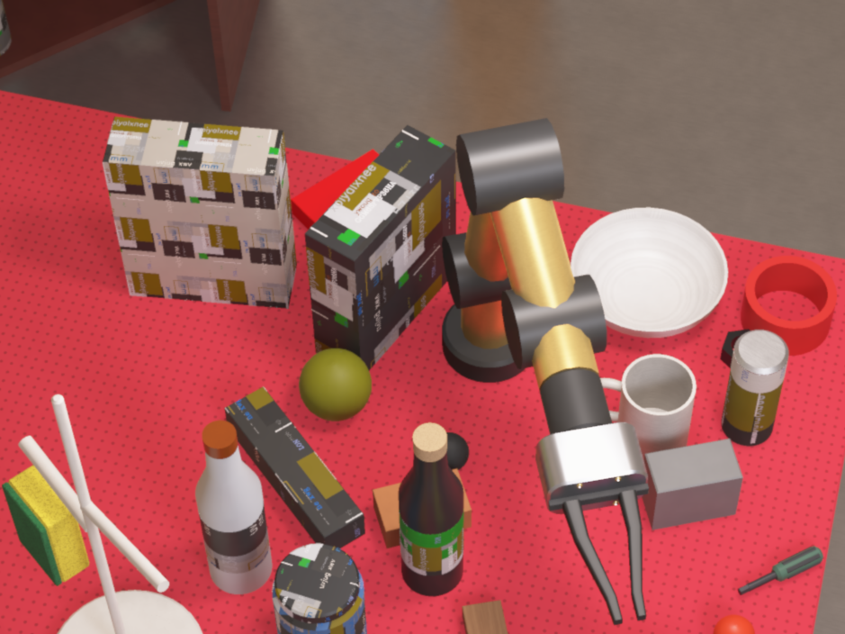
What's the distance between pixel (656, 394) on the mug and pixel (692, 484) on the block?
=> 0.14 meters
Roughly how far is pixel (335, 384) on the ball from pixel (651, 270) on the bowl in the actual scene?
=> 0.38 meters
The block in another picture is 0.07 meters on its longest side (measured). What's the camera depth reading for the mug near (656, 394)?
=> 2.15 meters
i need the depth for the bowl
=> 2.27 meters
